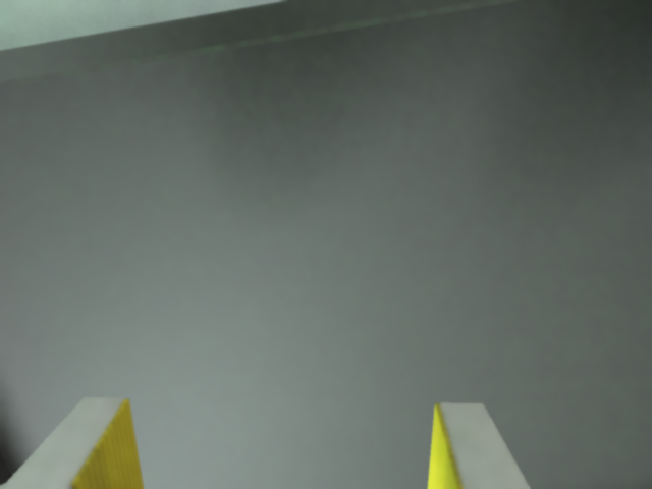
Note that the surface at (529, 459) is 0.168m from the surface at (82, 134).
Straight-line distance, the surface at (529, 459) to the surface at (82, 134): 0.168m.
